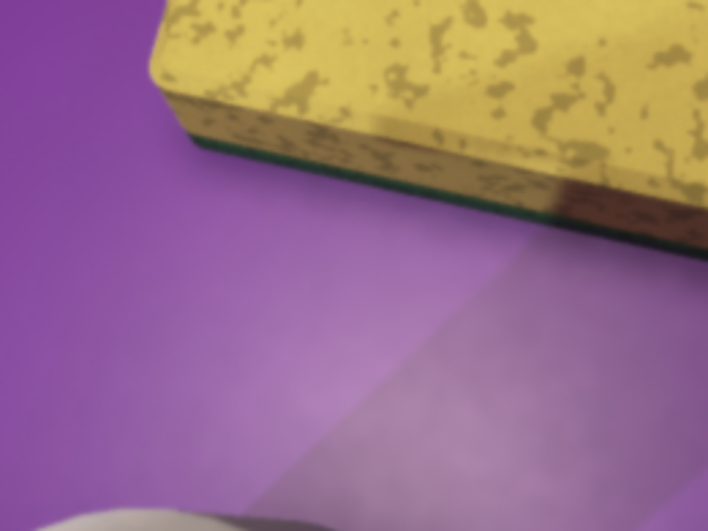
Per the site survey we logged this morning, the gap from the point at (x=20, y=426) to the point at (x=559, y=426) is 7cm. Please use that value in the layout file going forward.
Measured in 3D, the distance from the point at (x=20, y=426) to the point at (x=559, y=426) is 7cm.
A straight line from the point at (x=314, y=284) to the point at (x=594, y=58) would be 5cm long.
